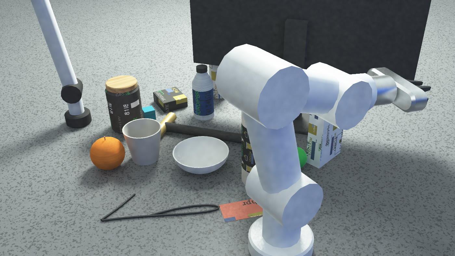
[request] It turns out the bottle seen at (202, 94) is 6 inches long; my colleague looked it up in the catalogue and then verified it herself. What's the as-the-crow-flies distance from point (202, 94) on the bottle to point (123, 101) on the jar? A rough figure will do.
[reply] around 8 inches
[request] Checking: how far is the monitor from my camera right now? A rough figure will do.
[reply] around 43 inches
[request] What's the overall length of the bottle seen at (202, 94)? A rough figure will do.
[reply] 6 inches
